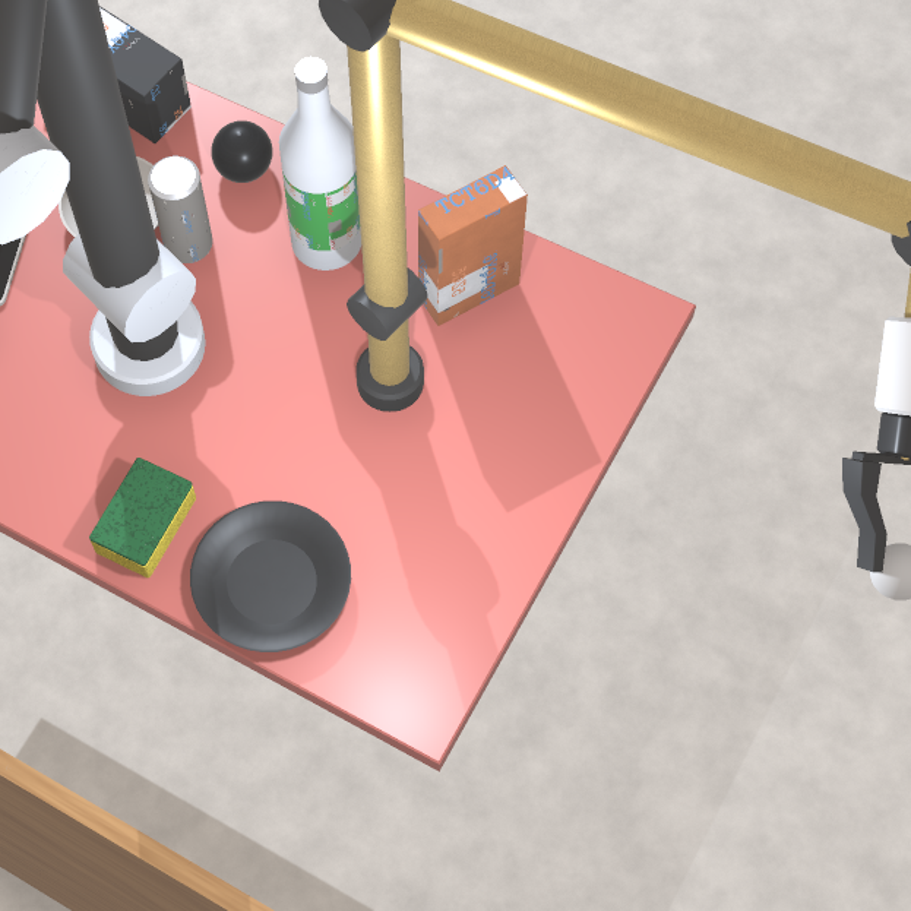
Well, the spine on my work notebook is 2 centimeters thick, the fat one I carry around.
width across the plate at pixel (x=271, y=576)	16 centimeters.
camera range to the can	188 centimeters.
